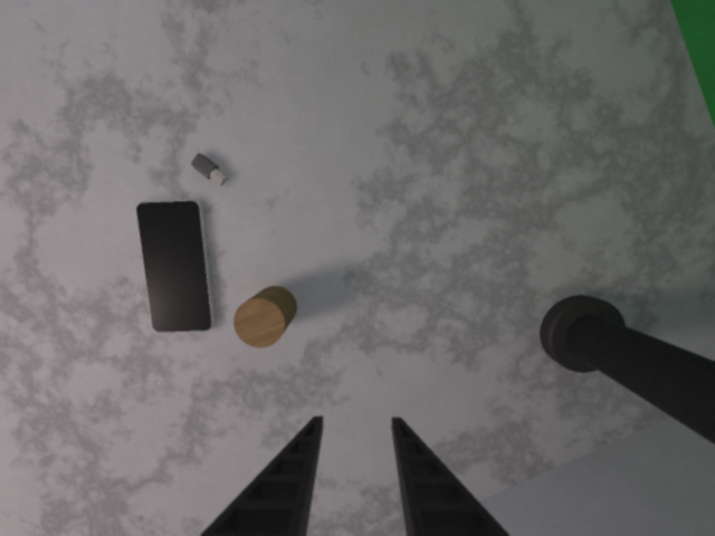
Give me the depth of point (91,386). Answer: approximately 0.393 meters
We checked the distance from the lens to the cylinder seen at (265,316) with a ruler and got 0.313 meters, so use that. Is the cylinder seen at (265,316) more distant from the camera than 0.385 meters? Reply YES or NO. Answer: NO
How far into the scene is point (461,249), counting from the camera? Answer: approximately 0.366 meters
